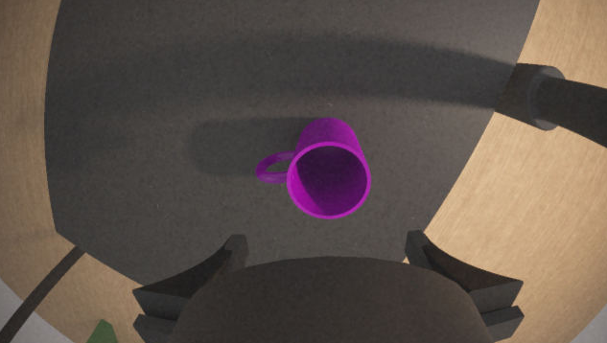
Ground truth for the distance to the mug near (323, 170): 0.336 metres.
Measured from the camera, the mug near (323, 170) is 0.336 metres away.
